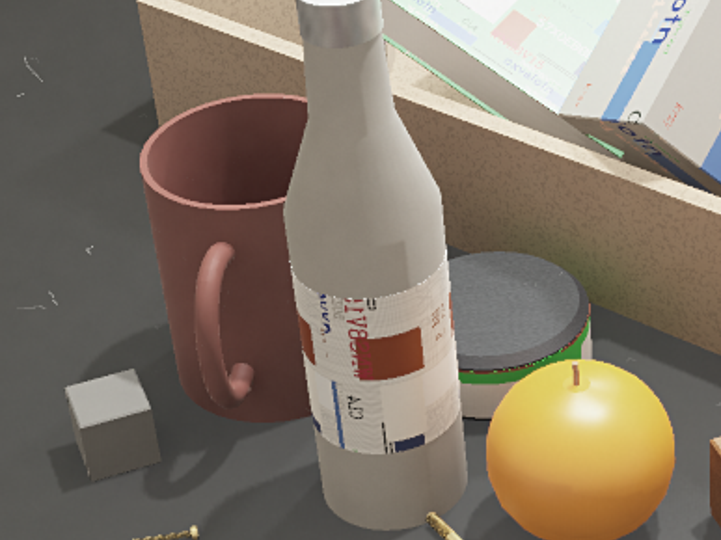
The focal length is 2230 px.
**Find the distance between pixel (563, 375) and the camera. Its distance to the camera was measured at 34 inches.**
34 inches

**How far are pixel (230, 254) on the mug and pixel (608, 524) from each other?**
7.5 inches

